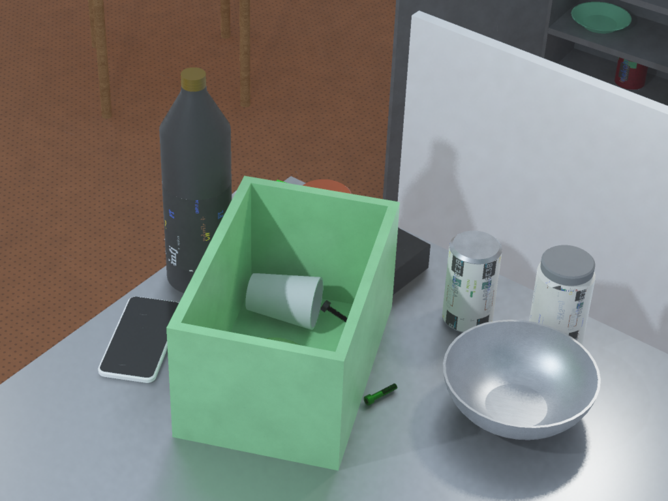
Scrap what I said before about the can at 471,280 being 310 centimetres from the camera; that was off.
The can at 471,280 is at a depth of 176 centimetres.
